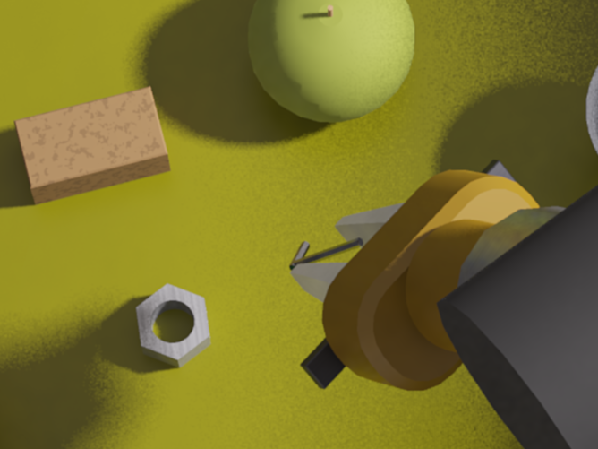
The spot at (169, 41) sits 1.91 m from the camera.
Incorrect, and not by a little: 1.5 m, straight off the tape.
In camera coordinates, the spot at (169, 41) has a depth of 1.5 m.
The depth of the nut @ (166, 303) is 1.46 m.
